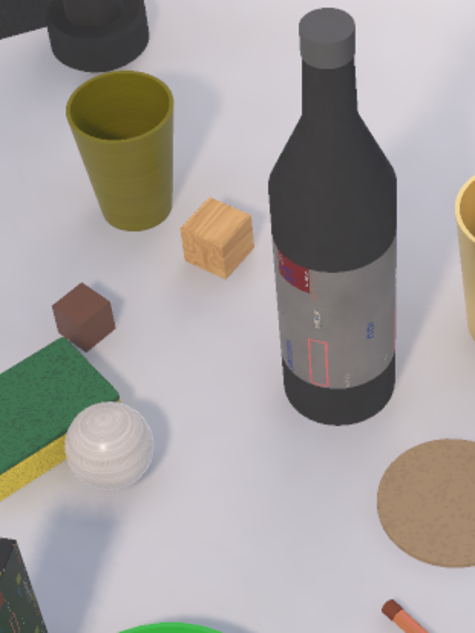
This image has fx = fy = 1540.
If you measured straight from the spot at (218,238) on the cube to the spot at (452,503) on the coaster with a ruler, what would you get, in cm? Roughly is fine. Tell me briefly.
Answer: roughly 26 centimetres
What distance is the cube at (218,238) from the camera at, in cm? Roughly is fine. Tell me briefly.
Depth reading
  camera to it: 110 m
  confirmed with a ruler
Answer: Roughly 110 centimetres. The 110 m figure must have the wrong number or unit.
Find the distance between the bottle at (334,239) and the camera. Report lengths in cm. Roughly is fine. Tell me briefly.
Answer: That's 89 centimetres.
